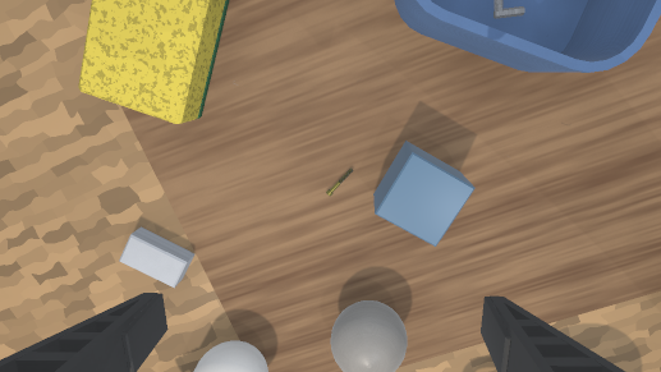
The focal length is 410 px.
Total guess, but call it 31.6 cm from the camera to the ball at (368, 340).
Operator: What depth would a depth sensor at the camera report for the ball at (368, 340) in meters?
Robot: 0.276
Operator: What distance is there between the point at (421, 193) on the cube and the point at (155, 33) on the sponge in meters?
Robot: 0.185
